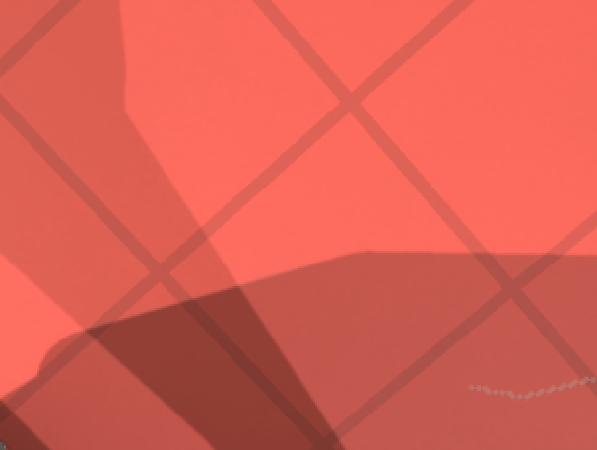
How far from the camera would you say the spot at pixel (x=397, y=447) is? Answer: 11.3 centimetres
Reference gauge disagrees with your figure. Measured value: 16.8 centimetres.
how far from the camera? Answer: 16.8 centimetres
